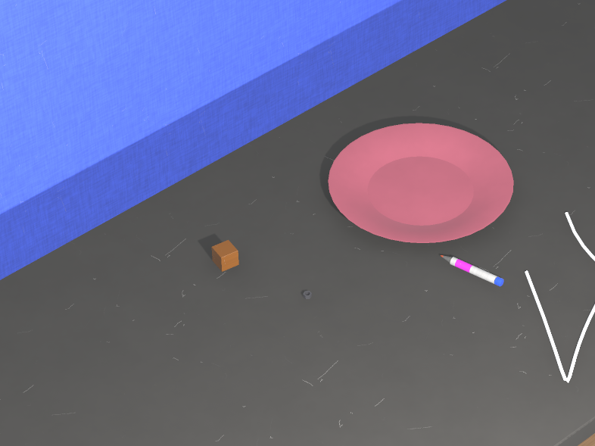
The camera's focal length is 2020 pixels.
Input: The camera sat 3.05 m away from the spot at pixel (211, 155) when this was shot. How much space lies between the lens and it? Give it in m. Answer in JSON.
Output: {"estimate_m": 3.05}
